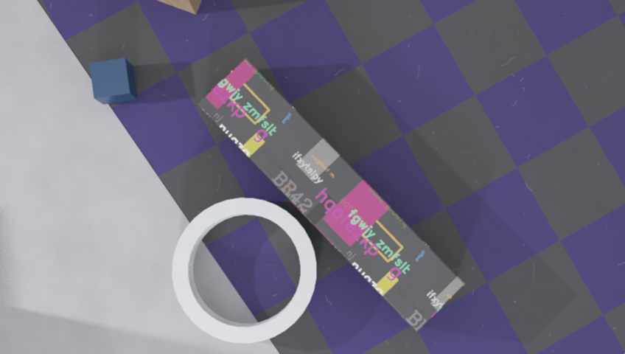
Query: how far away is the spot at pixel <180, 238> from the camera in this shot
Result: 0.539 m
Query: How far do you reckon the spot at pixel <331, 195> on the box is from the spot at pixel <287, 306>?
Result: 0.084 m
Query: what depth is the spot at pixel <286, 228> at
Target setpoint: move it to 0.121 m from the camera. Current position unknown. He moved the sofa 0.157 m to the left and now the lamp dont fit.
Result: 0.54 m
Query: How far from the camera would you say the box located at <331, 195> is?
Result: 0.528 m
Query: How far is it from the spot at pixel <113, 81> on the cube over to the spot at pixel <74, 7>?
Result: 0.073 m
